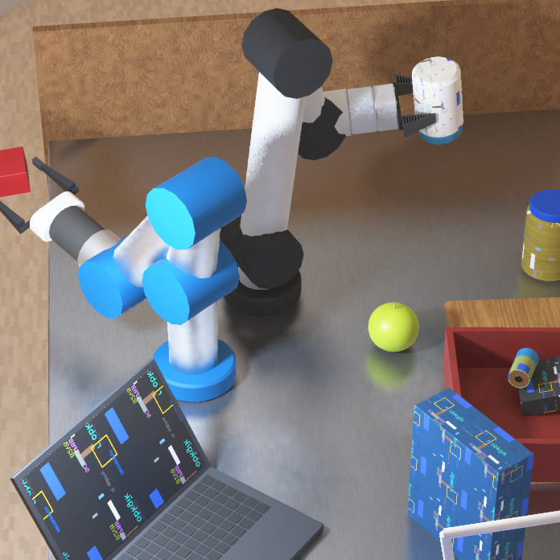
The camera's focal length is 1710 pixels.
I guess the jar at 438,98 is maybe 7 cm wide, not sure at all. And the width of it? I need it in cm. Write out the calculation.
Depth ≈ 272.4 cm
Endpoints: (414, 101), (462, 99)
Size in pixels = √((462 − 414)² + (101 − 99)²) = 48 px
True size = depth × size in pixels ÷ focal length = 272.4 × 48 ÷ 1710 = 7.6 cm
